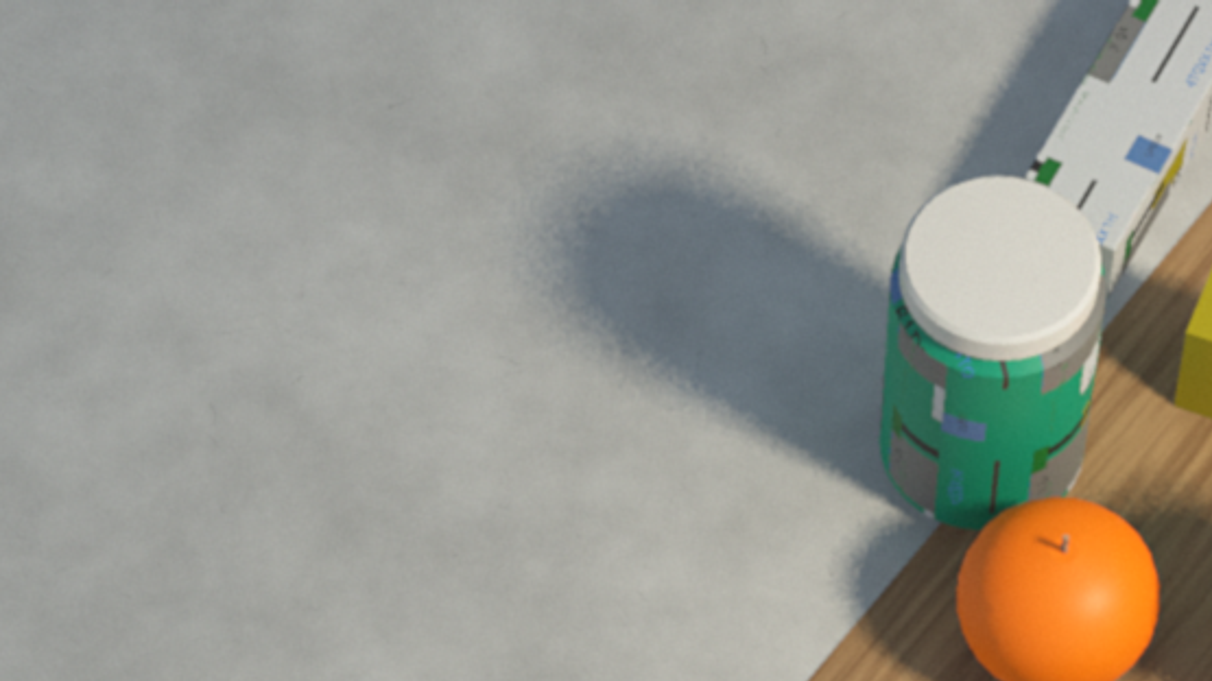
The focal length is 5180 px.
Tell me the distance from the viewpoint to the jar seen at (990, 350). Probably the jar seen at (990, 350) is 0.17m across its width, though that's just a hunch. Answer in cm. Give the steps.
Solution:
Actual size ≈ 7.8 cm
Opposite edges: (887, 346), (1094, 360)
Size in pixels = sqrt((1094 - 887)^2 + (360 - 346)^2) = 207 px
Depth = focal length * actual size / size in pixels = 5180 * 7.8 / 207 = 195.2 cm
